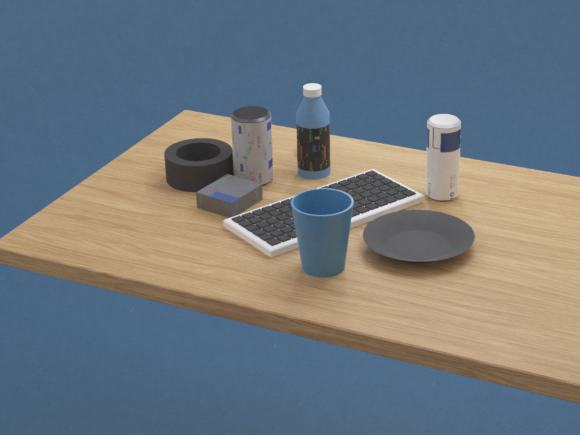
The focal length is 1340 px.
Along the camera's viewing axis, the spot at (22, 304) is 3.08 meters out.
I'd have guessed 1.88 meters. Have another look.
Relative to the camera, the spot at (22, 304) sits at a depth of 3.08 meters.
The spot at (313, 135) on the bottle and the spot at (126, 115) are 1.96 meters apart.
